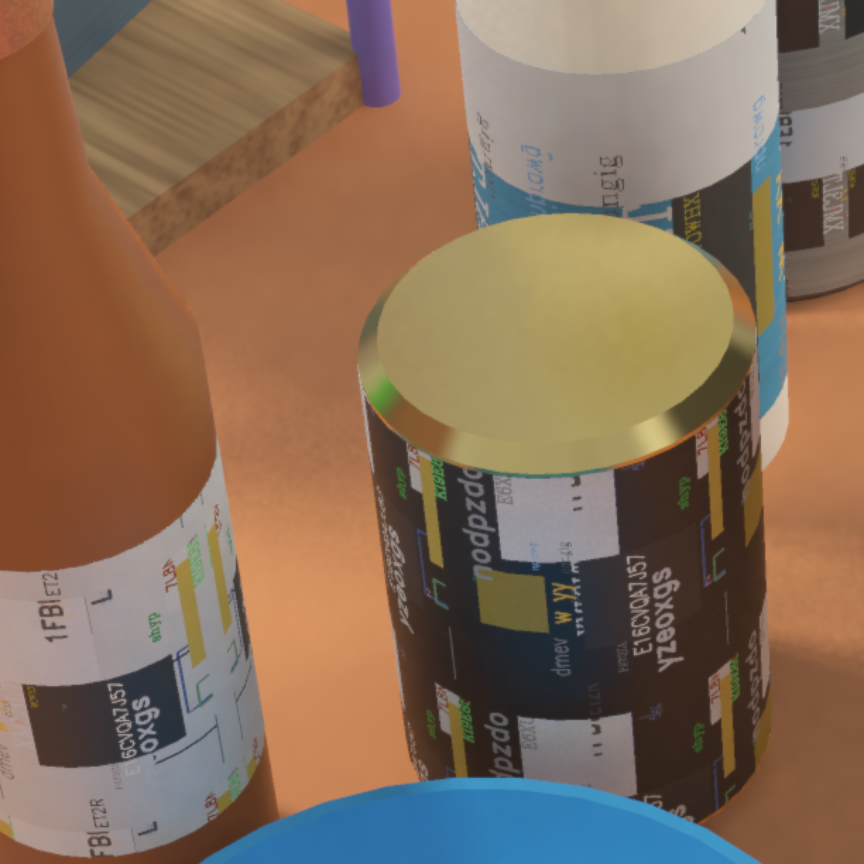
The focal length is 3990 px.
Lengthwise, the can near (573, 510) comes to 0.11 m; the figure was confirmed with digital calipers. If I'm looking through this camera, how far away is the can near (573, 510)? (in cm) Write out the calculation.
True size ≈ 11.0 cm (your figure)
Endpoints: (551, 215), (574, 784)
Size in the image = √((574 − 551)² + (784 − 215)²) = 569 px
Distance from the camera = focal length × true size ÷ size in the image = 3990 × 11.0 ÷ 569 = 77.1 cm
